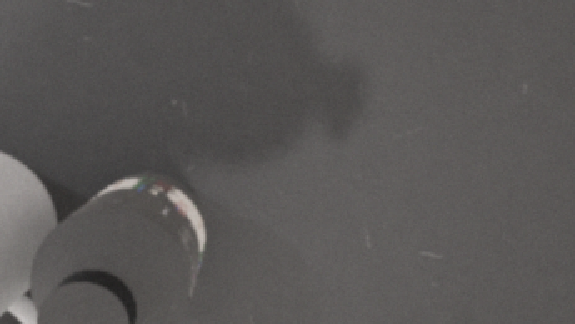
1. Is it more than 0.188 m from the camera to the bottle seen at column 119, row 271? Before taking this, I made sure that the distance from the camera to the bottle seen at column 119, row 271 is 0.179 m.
No
